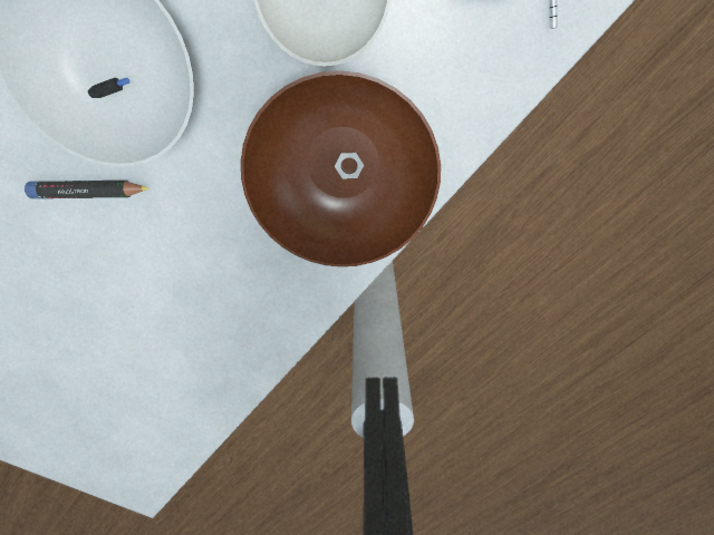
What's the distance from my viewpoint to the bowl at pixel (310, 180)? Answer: 44.4 centimetres
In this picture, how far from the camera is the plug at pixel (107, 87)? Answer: 38.9 centimetres
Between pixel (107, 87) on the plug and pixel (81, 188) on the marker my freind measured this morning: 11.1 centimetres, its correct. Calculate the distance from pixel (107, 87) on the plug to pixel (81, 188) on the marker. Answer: 11.1 centimetres
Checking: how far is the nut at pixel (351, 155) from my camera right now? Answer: 41.6 centimetres
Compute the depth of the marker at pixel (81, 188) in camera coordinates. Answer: 43.5 centimetres
